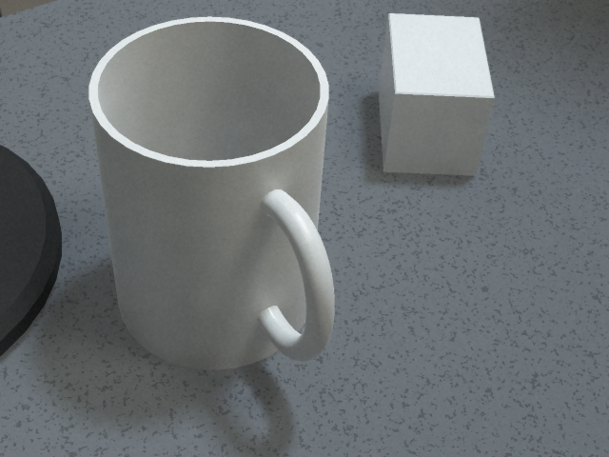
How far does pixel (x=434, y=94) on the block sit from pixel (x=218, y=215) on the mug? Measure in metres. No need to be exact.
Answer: About 0.15 m.
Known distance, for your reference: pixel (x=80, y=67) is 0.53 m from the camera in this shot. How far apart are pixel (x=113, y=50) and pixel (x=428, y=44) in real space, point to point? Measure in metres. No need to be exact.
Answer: About 0.18 m.
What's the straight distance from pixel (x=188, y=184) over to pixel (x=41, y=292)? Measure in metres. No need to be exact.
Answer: About 0.12 m.
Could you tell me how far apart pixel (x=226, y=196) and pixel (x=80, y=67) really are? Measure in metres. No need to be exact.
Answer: About 0.24 m.
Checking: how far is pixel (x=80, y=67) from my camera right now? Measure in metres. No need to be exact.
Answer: 0.53 m.
